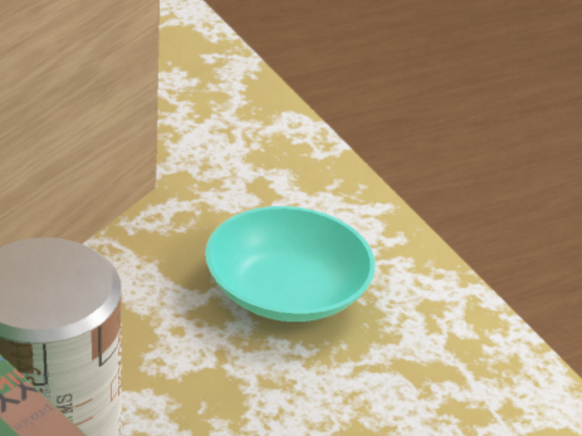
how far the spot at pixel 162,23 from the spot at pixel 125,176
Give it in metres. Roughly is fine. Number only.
0.26
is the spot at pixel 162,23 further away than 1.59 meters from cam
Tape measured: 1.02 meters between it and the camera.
nope
